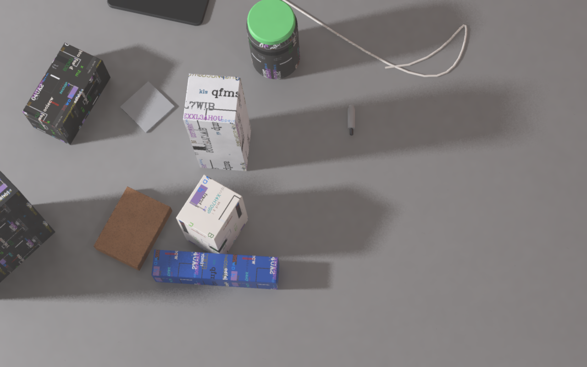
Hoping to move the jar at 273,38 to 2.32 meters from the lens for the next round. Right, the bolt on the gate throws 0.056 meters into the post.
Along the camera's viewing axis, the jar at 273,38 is 1.7 meters out.
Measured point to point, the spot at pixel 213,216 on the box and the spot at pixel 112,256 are 0.2 meters apart.
